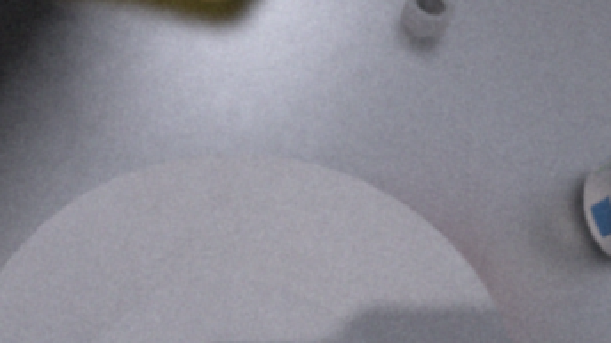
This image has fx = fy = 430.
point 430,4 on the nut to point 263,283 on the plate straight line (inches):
6.8
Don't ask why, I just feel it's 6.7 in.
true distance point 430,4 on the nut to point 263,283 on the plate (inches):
6.8
